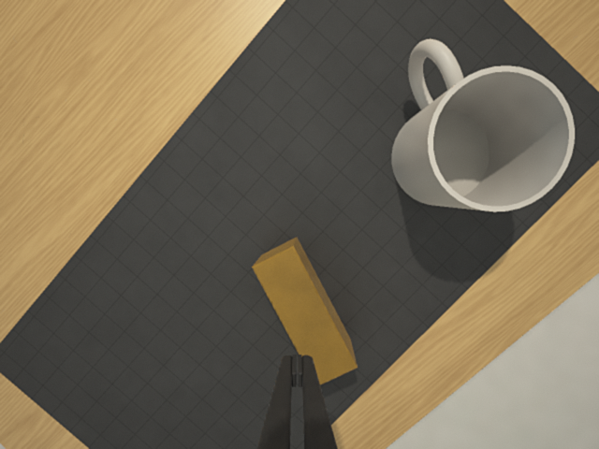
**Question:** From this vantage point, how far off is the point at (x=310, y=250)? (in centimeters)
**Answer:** 28.4 centimetres

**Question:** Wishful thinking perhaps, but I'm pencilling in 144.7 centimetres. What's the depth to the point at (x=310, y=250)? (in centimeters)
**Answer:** 28.4 centimetres

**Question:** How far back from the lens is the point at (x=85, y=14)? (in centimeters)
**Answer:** 27.4 centimetres

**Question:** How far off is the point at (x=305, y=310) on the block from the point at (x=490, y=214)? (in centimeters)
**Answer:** 17.3 centimetres

